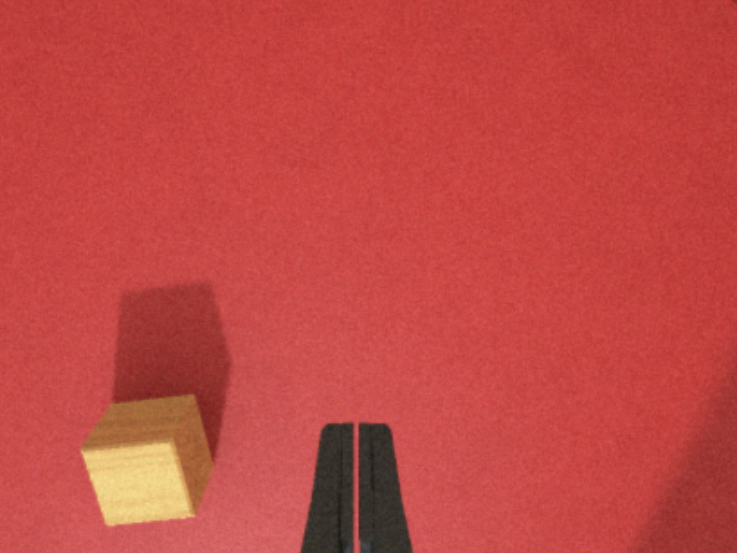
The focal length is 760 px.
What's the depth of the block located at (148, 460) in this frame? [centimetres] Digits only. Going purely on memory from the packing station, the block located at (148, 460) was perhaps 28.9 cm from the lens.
22.4

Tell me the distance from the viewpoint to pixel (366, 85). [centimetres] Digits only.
21.4

